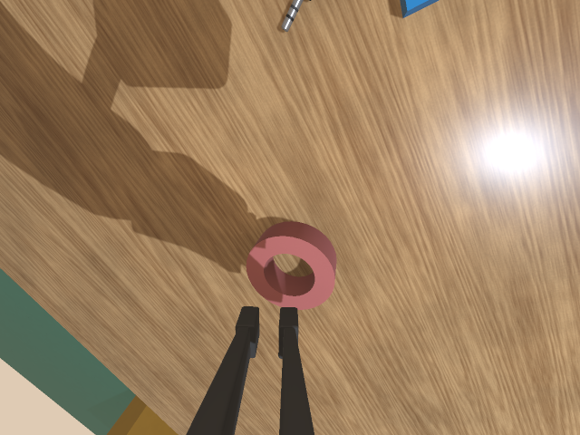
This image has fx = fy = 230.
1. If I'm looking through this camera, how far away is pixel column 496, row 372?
Pixel column 496, row 372 is at a depth of 15.7 cm.
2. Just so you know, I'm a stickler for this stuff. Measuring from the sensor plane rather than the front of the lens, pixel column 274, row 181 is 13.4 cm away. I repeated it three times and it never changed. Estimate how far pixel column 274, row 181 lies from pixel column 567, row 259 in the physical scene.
As the crow flies, pixel column 567, row 259 to pixel column 274, row 181 is 15.6 cm.
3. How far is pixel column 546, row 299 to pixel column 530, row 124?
A straight line from pixel column 546, row 299 to pixel column 530, row 124 would be 9.8 cm long.
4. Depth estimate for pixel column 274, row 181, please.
In camera coordinates, pixel column 274, row 181 has a depth of 13.4 cm.
